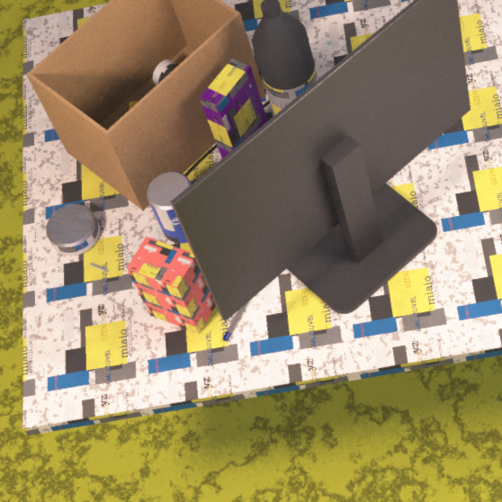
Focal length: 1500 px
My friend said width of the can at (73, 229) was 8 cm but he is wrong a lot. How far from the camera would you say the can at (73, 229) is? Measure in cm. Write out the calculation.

Actual span: about 8.3 cm
Endpoints: (51, 240), (96, 218)
Span in pixels = sqrt((96 - 51)^2 + (240 - 218)^2) = 50 px
Distance = focal length * actual span / span in pixels = 1500 * 8.3 / 50 = 249.0 cm
